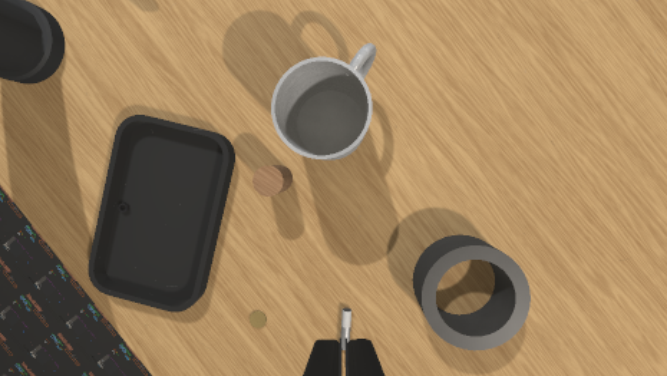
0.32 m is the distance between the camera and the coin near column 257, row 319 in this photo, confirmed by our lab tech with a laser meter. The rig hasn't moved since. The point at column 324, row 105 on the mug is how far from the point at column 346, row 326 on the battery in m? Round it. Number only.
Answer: 0.2
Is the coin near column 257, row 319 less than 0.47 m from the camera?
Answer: yes
